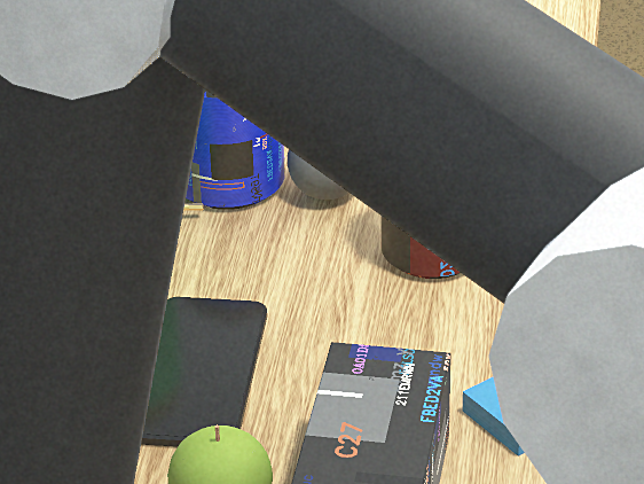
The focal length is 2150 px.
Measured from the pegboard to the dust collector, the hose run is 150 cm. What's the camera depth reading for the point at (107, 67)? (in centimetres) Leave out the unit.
69.4

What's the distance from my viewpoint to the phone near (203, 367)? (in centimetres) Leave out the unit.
137.9

